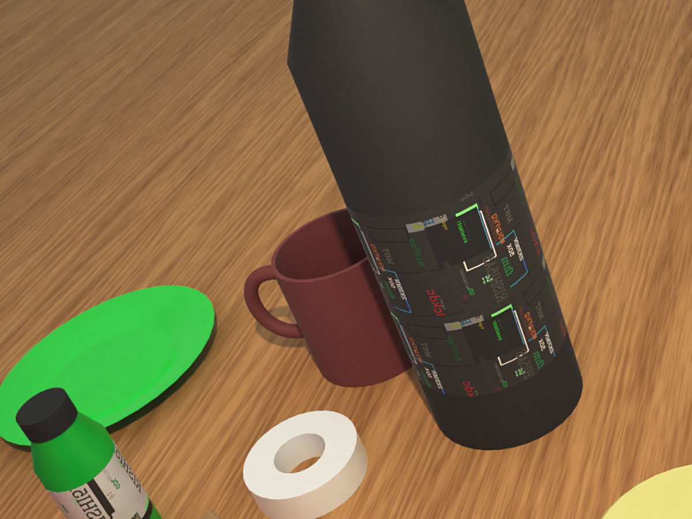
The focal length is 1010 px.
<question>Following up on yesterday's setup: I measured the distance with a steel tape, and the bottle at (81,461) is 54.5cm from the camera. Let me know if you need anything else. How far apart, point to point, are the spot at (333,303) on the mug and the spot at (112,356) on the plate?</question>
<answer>Roughly 25.1cm.</answer>
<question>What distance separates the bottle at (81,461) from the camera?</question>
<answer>54.5cm.</answer>
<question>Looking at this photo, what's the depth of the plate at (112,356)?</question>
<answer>Roughly 78.2cm.</answer>
